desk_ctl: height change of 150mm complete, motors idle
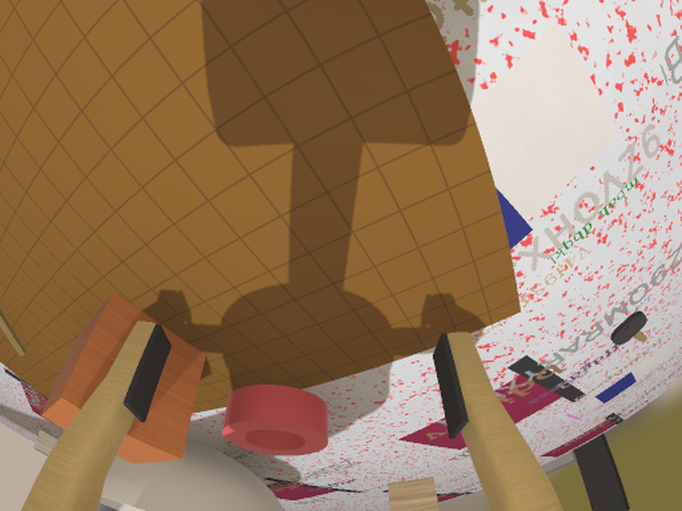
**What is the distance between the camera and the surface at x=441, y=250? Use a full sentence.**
The camera sees the surface at x=441, y=250 at a depth of 99mm.

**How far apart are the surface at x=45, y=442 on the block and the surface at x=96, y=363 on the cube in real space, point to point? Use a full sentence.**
Measured point to point, the surface at x=45, y=442 on the block and the surface at x=96, y=363 on the cube are 400mm apart.

